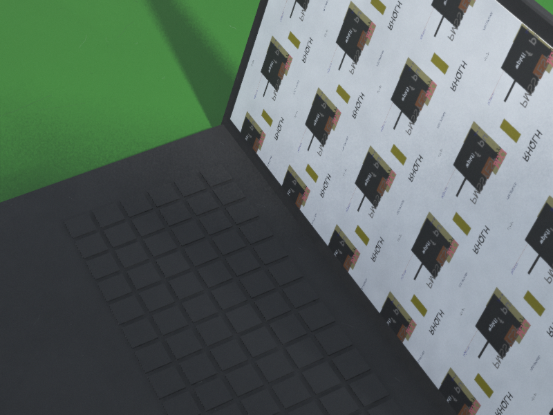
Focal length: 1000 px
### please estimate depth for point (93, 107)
73.1 cm

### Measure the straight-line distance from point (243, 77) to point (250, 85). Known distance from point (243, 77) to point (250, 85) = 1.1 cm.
1.1 cm

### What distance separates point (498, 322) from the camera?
51.2 cm

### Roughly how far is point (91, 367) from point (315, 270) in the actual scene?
14.9 cm

